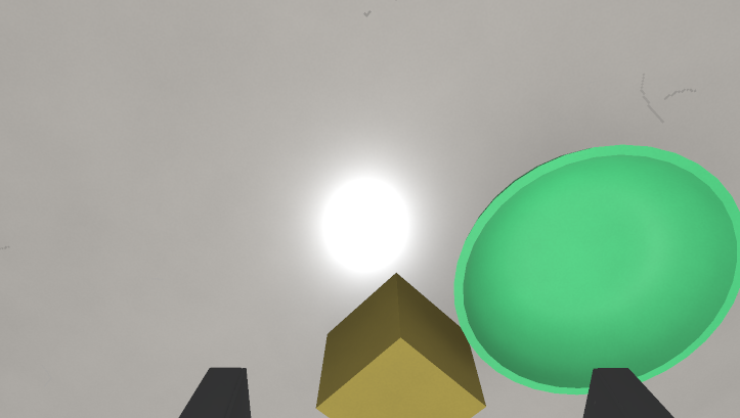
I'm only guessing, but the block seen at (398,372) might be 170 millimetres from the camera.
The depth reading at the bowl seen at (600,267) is 177 millimetres.
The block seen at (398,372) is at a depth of 153 millimetres.
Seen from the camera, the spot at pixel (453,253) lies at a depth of 180 millimetres.
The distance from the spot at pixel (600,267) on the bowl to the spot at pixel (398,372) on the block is 83 millimetres.
